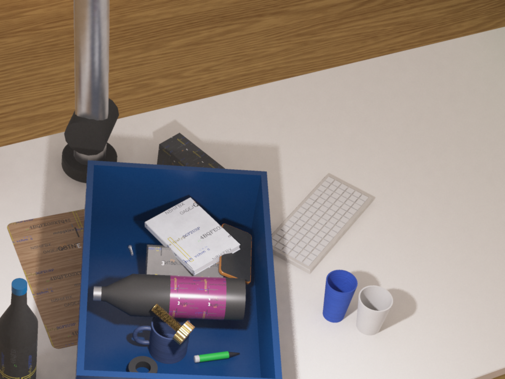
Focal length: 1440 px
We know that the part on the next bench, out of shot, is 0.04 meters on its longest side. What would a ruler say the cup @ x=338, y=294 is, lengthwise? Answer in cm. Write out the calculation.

Distance ≈ 314.7 cm
Edges: (337, 322), (342, 269)
Size in the image = sqrt((342 - 337)^2 + (322 - 269)^2) = 53 px
True size = distance * size in the image / focal length = 314.7 * 53 / 1440 = 11.6 cm
